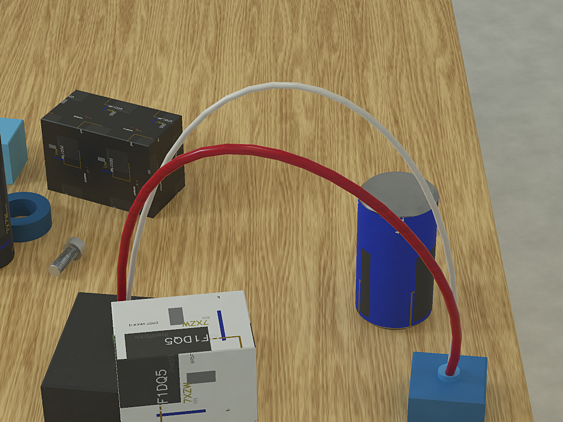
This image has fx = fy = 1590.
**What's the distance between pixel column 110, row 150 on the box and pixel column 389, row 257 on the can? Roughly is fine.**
Approximately 0.3 m

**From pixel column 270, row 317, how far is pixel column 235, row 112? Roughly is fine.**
Approximately 0.4 m

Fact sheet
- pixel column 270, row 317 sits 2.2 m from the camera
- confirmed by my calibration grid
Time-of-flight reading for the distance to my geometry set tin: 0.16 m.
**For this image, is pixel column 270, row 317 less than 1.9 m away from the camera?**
No

